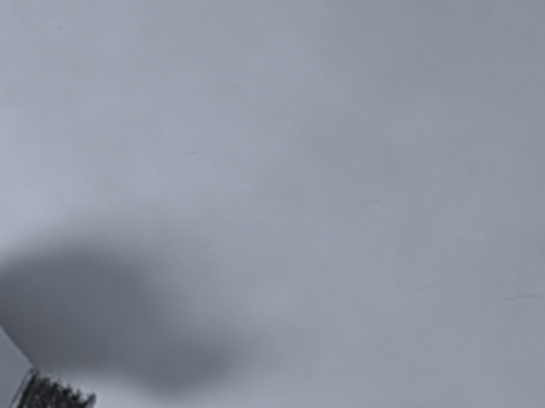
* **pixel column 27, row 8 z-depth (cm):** 33.6
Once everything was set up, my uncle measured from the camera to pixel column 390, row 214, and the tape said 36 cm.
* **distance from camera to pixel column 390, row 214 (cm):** 36
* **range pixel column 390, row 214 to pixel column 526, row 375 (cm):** 8.8
